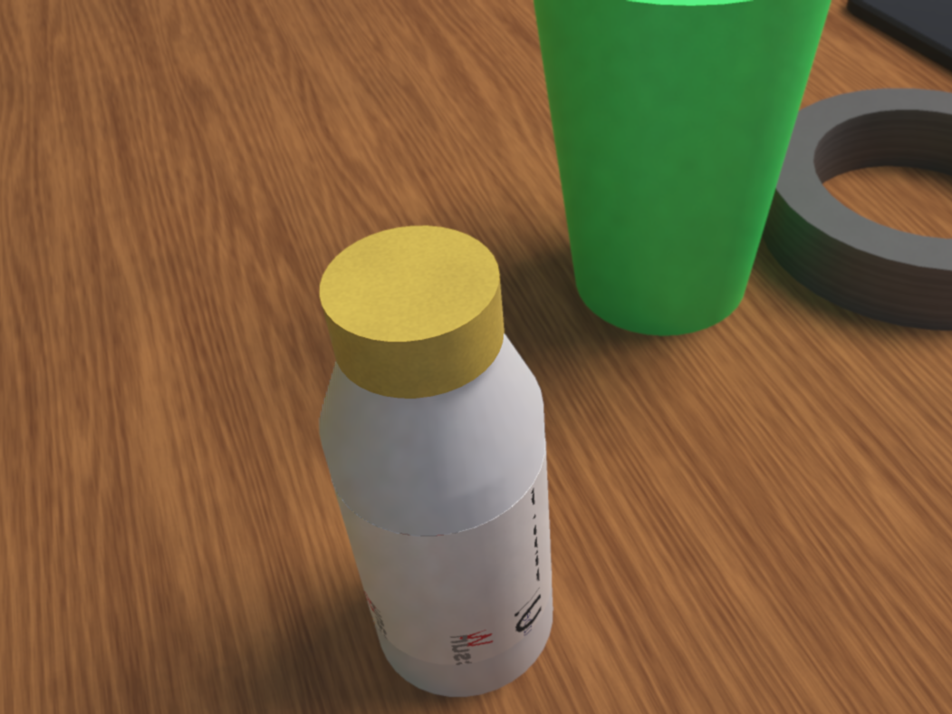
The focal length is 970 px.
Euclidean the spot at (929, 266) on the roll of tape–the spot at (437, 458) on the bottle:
184 millimetres
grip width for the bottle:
40 millimetres
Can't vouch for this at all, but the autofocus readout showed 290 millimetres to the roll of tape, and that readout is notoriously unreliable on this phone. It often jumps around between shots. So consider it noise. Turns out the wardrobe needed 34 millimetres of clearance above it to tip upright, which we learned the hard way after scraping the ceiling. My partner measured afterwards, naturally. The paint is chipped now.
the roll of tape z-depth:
288 millimetres
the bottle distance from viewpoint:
167 millimetres
